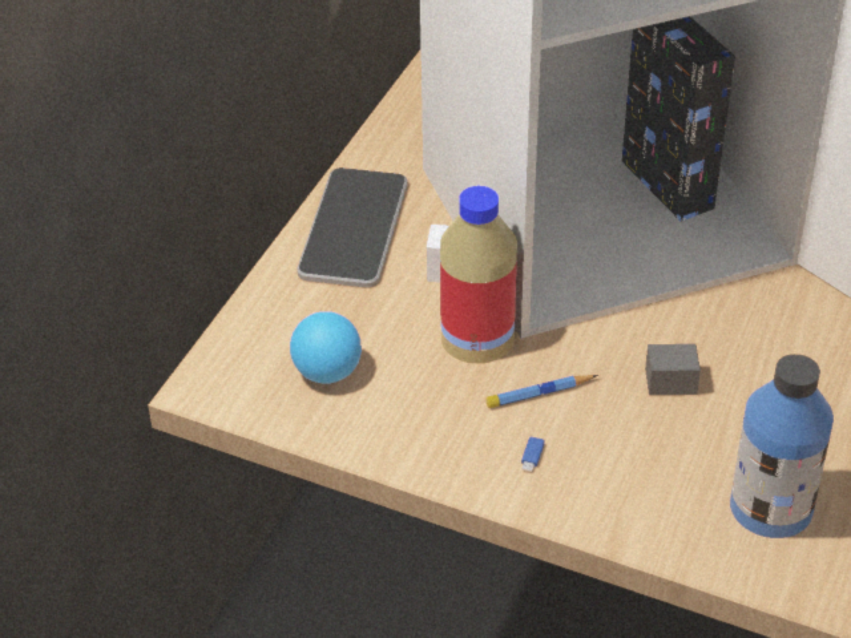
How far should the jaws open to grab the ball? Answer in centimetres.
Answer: Around 5 cm, I'd say.
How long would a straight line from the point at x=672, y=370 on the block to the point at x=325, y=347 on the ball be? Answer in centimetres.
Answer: Roughly 27 cm.
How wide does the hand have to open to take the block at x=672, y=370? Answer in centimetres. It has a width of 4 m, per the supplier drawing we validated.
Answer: That 4 m doesn't fit this picture. I'd estimate 4 cm.
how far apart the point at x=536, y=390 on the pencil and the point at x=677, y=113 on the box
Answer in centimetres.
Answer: Looks like 27 cm.
